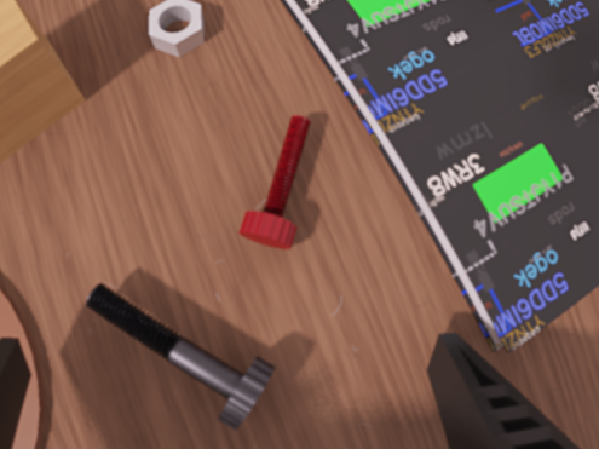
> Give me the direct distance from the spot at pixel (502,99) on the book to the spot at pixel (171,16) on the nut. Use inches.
That's roughly 4.2 inches.
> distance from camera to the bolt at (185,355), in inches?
Somewhere near 4.9 inches.
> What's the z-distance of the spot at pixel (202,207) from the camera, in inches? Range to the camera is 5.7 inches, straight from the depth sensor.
The answer is 5.7 inches.
